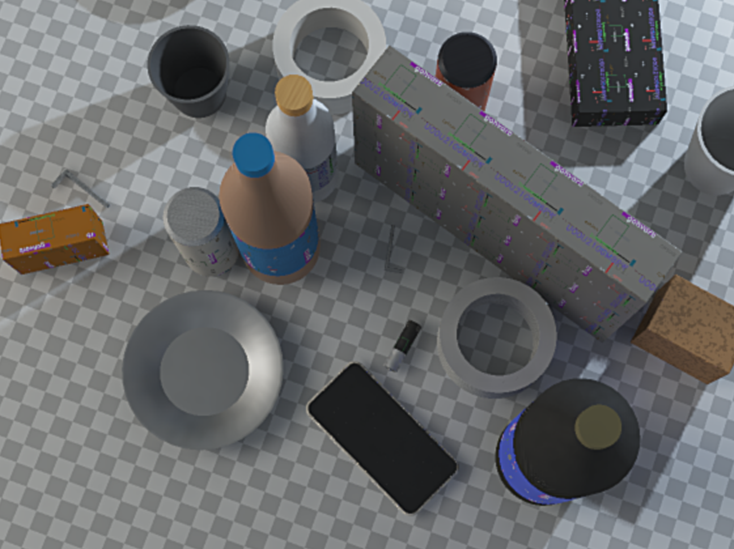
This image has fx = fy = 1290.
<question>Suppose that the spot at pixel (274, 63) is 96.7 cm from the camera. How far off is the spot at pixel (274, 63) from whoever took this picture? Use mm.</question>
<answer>967mm</answer>
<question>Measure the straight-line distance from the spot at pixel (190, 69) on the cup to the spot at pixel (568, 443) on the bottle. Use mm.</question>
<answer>433mm</answer>
